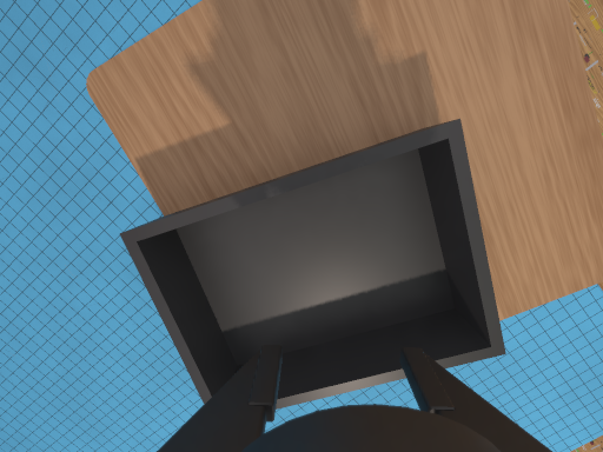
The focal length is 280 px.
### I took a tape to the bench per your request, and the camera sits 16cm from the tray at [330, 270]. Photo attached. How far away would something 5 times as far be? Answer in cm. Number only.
80

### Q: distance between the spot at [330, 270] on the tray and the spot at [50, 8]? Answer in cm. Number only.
19.3

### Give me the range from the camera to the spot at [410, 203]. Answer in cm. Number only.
14.9

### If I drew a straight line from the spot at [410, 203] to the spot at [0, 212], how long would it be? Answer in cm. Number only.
23.4

